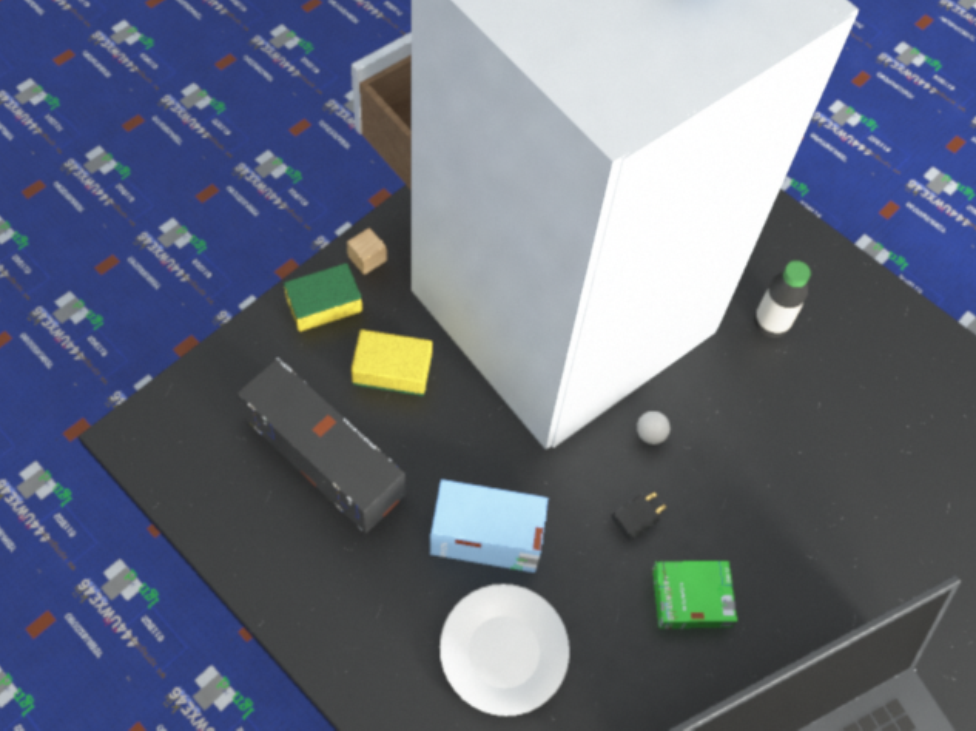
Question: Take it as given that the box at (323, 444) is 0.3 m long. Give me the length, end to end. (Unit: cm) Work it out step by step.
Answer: True size: about 30.0 cm, as given
So the length is 30.0 cm.
